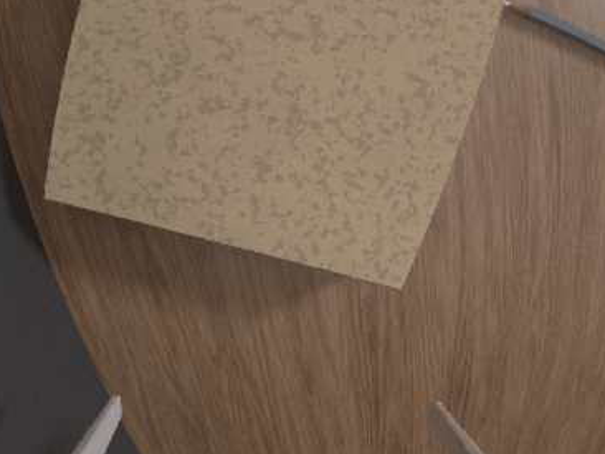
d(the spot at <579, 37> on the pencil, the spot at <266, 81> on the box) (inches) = 8
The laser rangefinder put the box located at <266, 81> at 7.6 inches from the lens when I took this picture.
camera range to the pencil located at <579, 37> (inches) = 9.1
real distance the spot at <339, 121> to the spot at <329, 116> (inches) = 0.2
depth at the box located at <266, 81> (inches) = 7.6
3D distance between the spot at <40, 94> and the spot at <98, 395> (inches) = 8
